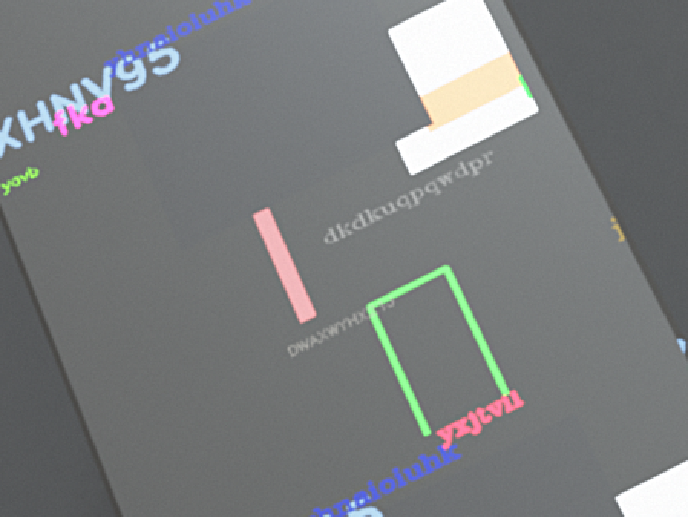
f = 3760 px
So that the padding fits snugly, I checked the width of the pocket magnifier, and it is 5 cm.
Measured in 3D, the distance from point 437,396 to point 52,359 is 26.7 cm.
